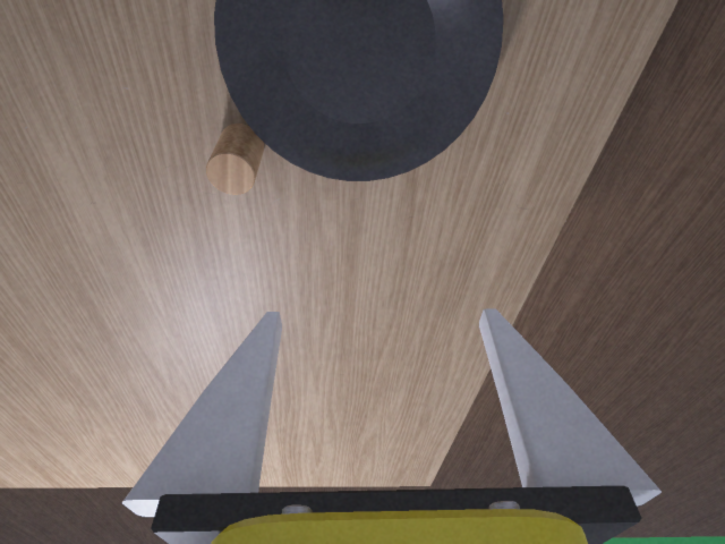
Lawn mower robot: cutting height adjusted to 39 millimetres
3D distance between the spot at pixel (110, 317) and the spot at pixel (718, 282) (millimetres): 2028
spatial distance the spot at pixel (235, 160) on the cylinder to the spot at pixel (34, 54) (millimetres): 158
